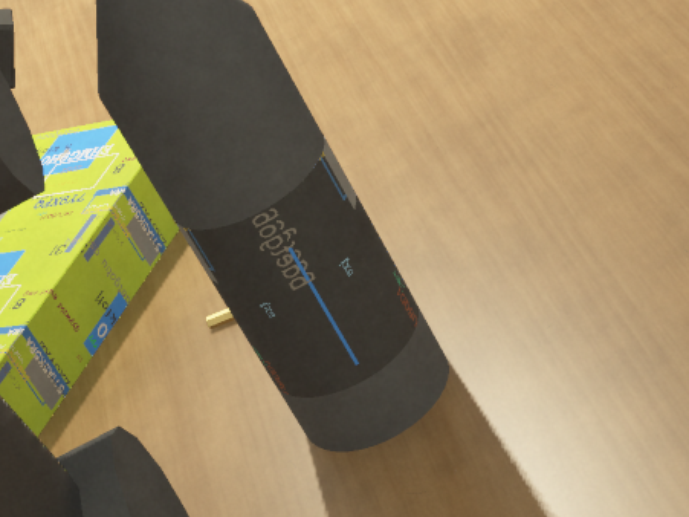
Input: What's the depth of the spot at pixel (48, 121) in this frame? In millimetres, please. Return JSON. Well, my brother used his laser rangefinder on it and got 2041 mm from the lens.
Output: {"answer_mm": 2041}
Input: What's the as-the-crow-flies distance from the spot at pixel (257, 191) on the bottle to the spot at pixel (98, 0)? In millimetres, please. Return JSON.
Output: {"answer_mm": 155}
